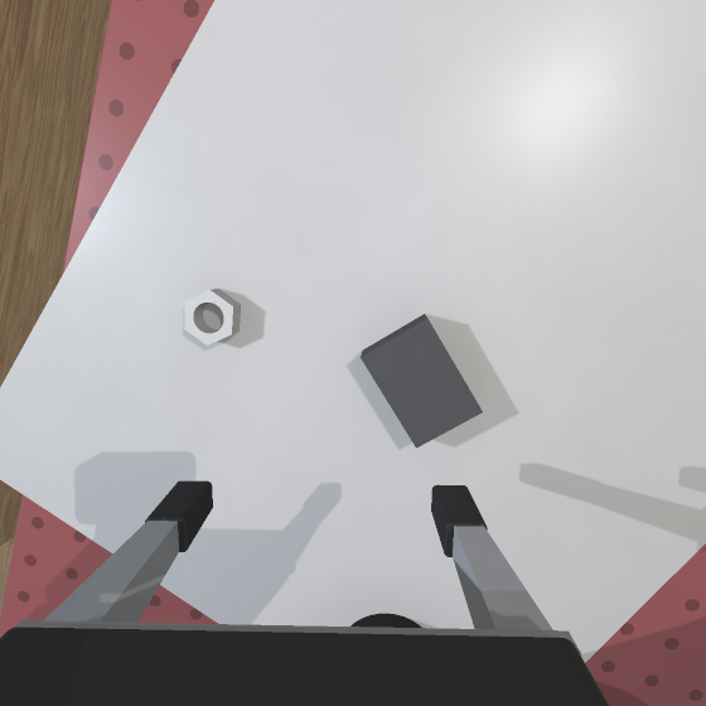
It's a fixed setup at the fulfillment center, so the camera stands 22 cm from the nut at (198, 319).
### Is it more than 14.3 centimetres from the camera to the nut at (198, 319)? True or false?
true

